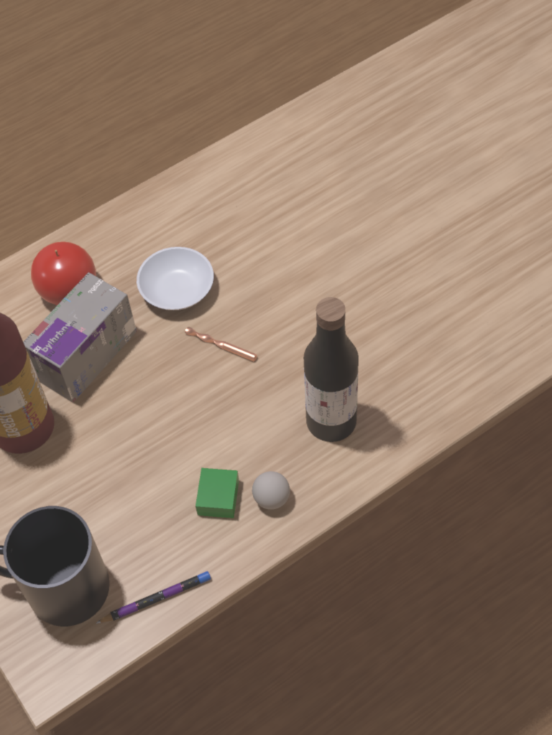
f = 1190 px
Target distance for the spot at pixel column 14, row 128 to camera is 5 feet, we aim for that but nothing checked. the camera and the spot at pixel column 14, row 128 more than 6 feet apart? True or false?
True
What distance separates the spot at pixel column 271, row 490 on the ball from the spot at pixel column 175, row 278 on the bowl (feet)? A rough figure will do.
Approx. 1 foot
